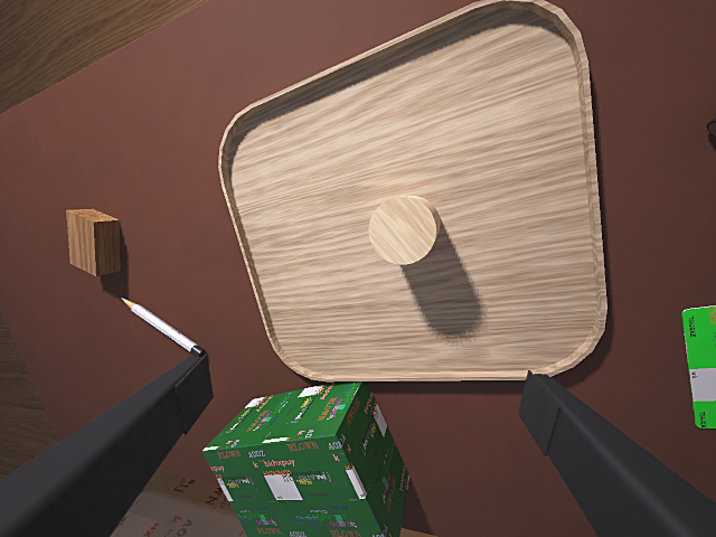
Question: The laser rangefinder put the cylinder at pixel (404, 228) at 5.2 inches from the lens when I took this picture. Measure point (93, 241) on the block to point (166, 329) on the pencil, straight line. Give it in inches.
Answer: Roughly 3.5 inches

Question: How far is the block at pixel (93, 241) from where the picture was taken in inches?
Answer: Roughly 9 inches

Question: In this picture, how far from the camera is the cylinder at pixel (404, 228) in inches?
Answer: 5.2 inches

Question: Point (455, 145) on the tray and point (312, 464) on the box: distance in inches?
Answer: Roughly 7.4 inches

